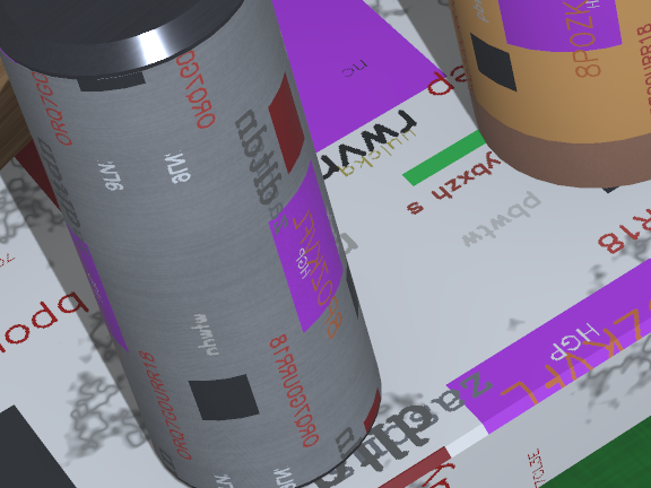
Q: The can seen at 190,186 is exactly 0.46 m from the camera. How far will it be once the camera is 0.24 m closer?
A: 0.22 m
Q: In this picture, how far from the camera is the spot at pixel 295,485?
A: 0.52 m
